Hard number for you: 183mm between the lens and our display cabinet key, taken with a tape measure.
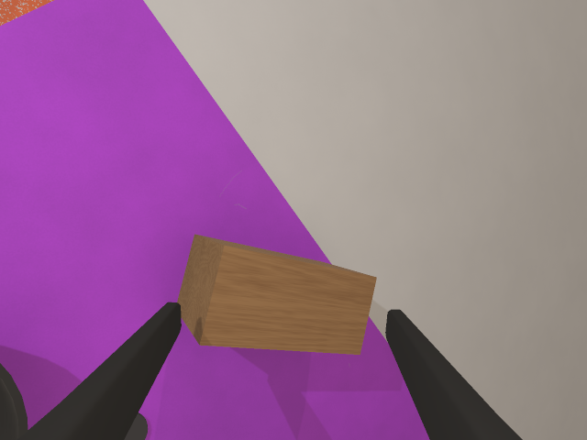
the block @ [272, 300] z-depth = 162mm
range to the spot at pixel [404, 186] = 276mm
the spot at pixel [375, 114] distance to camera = 258mm
